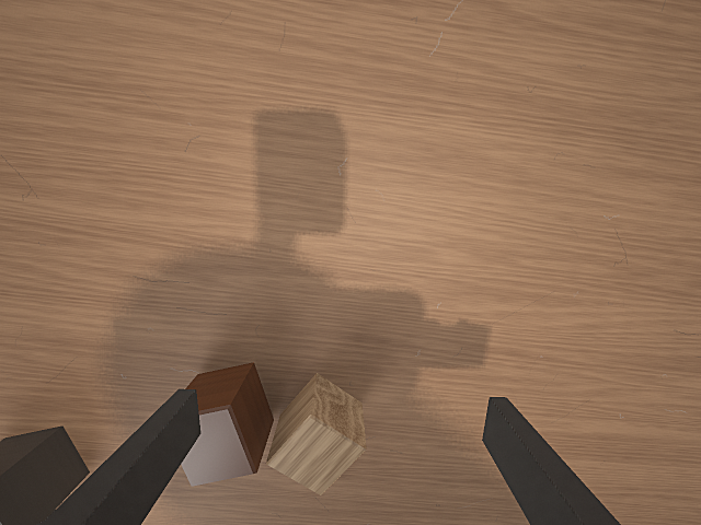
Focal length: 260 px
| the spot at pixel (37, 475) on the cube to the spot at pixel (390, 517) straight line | 0.195 m |
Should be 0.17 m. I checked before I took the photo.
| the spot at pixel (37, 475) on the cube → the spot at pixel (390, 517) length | 0.17 m |
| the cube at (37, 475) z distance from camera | 0.113 m |
